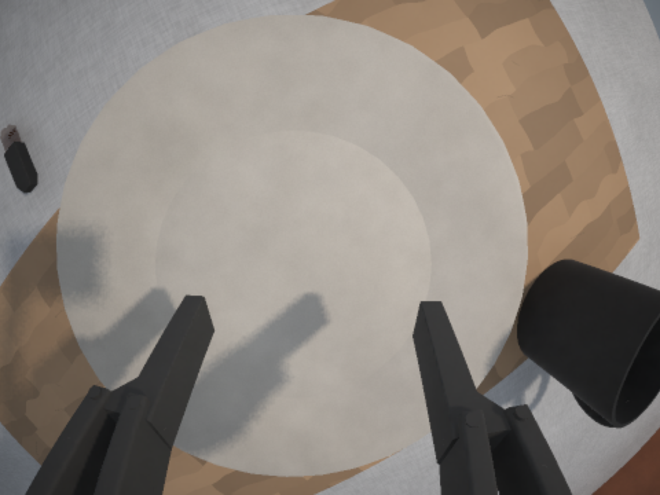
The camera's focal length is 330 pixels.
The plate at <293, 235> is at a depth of 17 cm.
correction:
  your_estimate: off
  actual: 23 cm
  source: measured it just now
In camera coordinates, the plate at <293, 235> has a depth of 23 cm.
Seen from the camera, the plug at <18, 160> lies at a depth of 18 cm.
